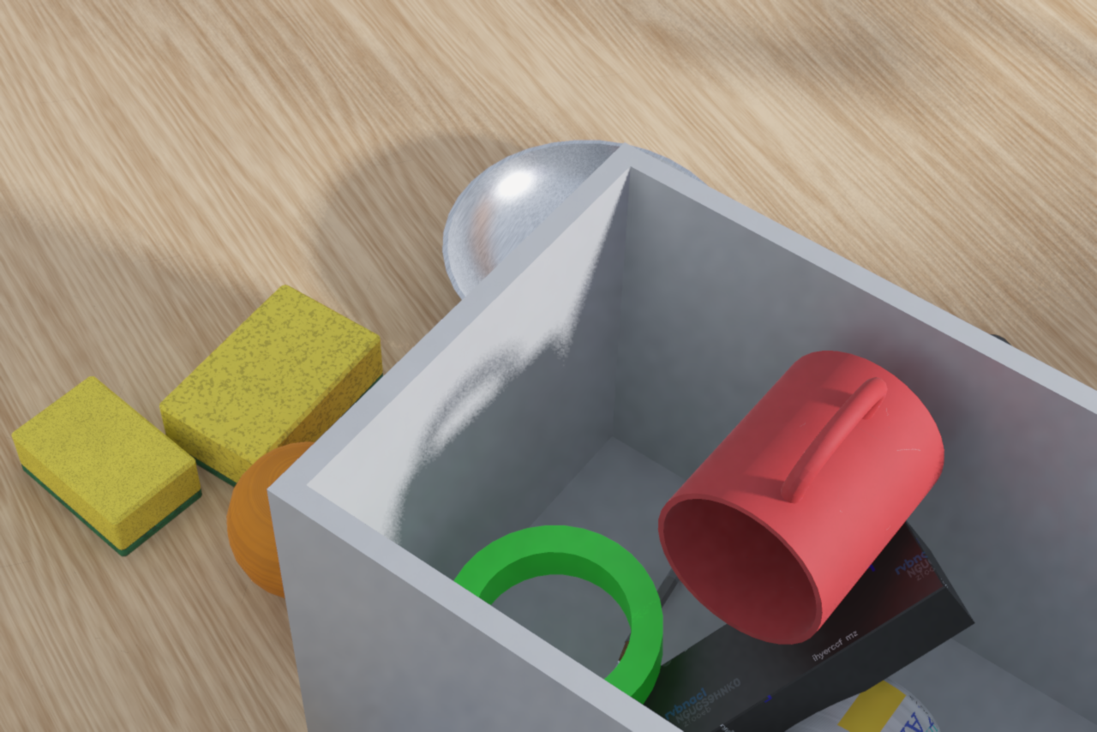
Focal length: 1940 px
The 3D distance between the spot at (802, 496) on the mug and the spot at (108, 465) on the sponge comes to 41 centimetres.
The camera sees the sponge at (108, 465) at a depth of 105 centimetres.
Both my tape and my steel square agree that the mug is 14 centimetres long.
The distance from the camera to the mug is 85 centimetres.
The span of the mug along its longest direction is 14 centimetres.
